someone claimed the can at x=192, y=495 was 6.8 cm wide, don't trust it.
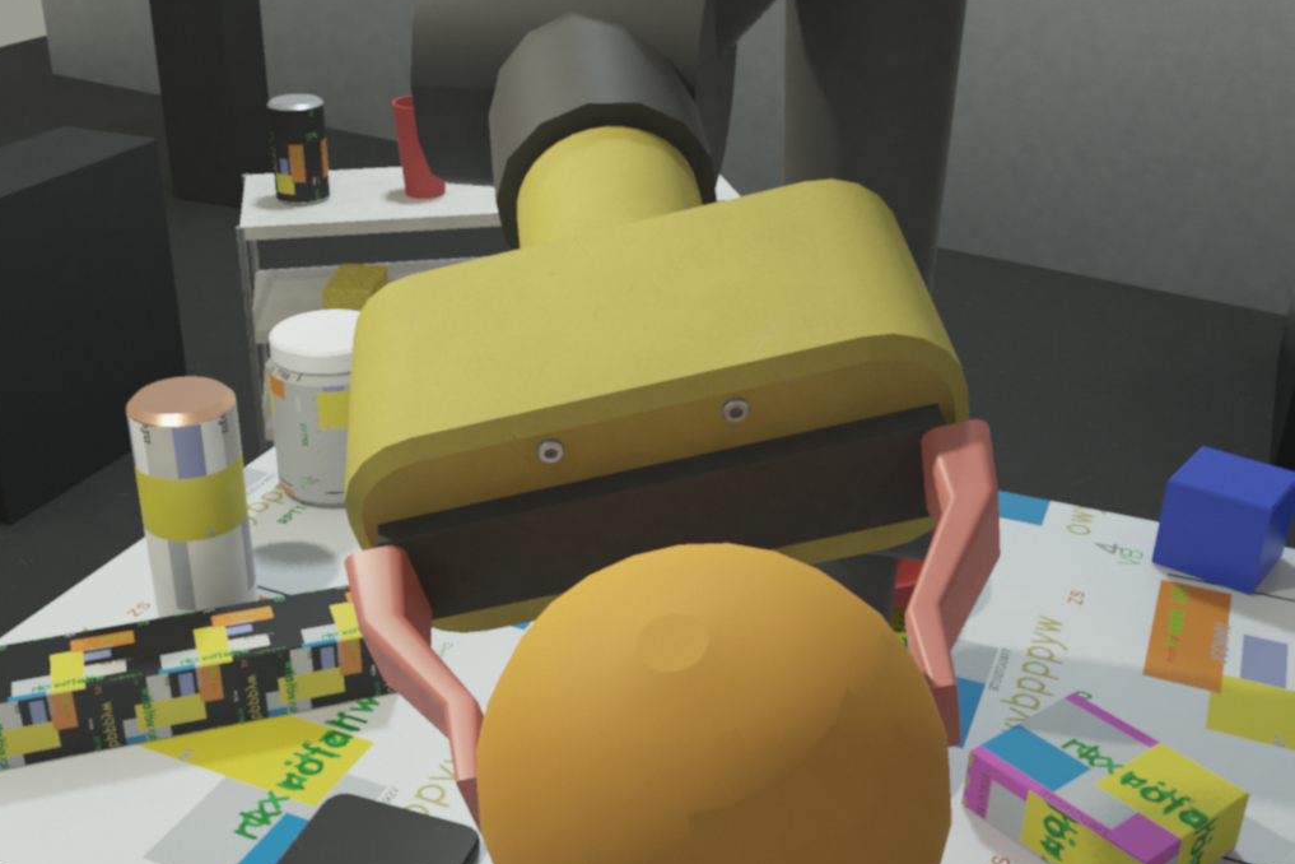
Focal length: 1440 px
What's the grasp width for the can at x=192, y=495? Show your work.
Depth ~ 72.2 cm
Edge pixels: (140, 501), (244, 485)
Apparent size = sqrt((244 - 140)**2 + (501 - 485)**2) = 105 px
Physical size = depth * apparent size / focal length = 72.2 * 105 / 1440 = 5.3 cm
